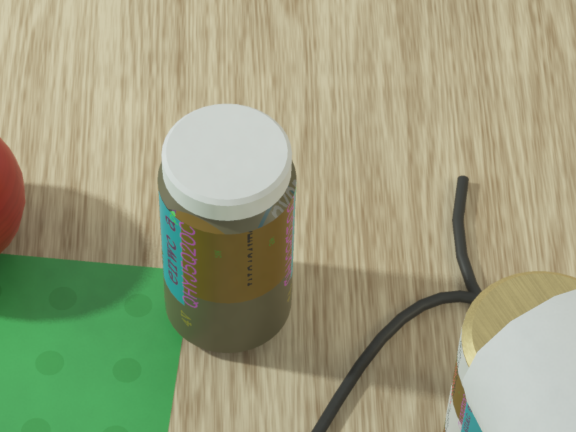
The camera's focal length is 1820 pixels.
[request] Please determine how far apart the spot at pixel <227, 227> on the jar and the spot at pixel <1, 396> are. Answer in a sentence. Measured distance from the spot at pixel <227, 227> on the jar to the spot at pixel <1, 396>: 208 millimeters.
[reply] It comes to 208 millimeters.
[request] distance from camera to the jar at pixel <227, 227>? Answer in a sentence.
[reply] The depth is 1087 millimeters.
